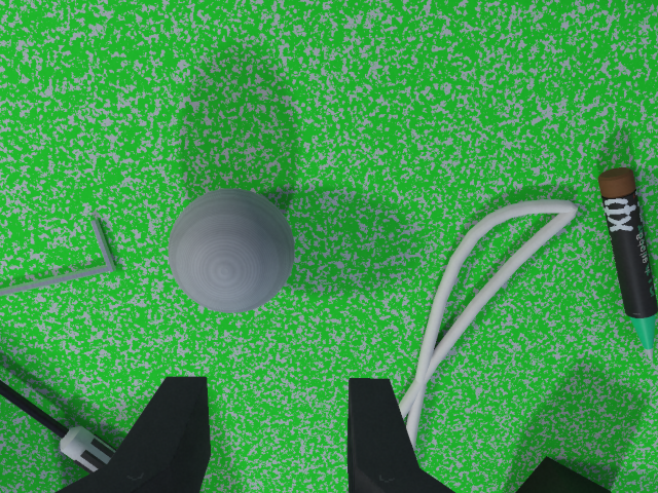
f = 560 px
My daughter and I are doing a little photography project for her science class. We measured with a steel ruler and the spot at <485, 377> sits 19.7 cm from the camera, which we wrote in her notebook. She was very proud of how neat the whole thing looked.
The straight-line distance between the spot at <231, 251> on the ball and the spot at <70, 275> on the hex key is 6.7 cm.
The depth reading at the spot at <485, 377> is 19.7 cm.
